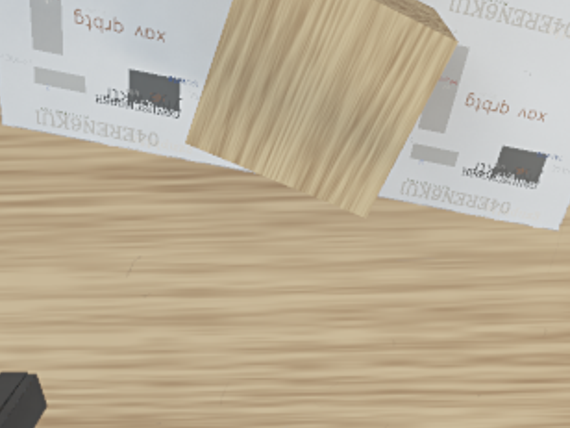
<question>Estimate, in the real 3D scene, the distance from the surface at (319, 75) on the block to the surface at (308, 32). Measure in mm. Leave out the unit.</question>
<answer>10</answer>
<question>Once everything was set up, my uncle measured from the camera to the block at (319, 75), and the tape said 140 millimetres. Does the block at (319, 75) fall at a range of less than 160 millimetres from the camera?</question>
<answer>yes</answer>
